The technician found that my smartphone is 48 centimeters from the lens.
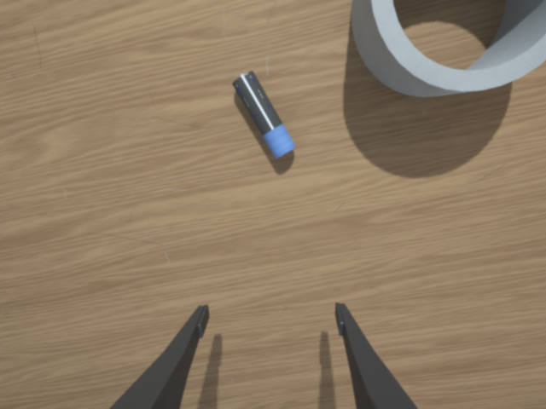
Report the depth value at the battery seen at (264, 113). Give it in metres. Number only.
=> 0.181
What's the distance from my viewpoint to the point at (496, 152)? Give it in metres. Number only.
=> 0.191
